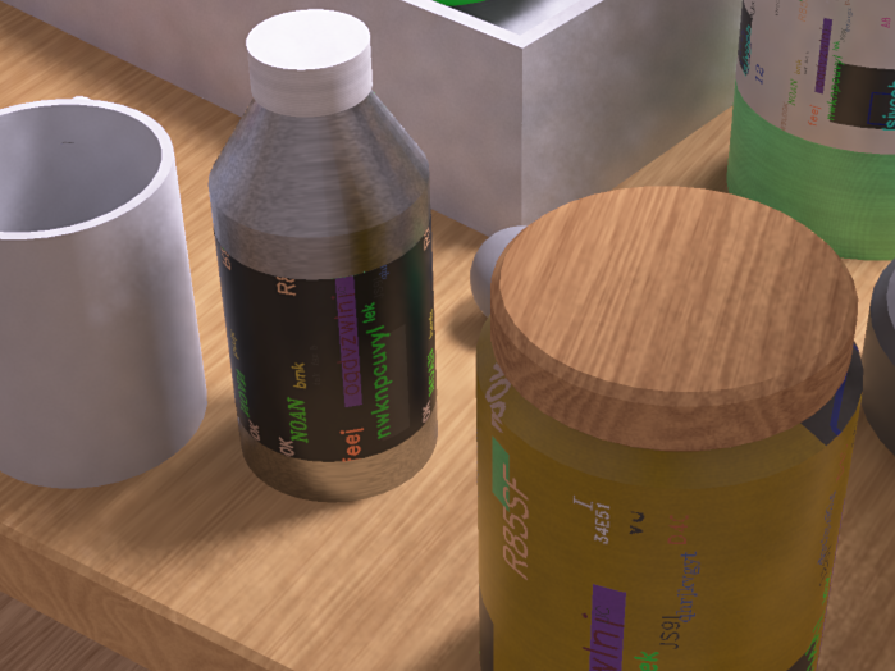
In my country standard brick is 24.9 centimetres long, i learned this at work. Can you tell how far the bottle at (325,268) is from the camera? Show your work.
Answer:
Real span ≈ 5.5 cm
Edge pixels: (218, 260), (431, 251)
Span in the image = √((431 - 218)² + (260 - 251)²) = 213 px
Focal length ≈ 1740 px
Distance from the camera = focal length · real span / span in the image = 1740 · 5.5 / 213 = 44.9 cm
